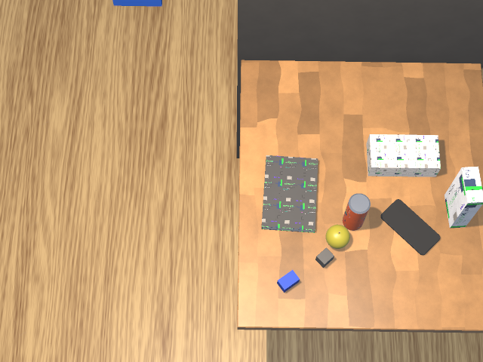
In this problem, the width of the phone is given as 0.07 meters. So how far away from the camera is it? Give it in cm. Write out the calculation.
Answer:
Actual size ≈ 7.0 cm (your figure)
Edges: (401, 236), (419, 217)
Size in the image = sqrt((419 - 401)^2 + (236 - 217)^2) = 26 px
Focal length ≈ 870 px
Depth = focal length * actual size / size in the image = 870 * 7.0 / 26 = 234.2 cm
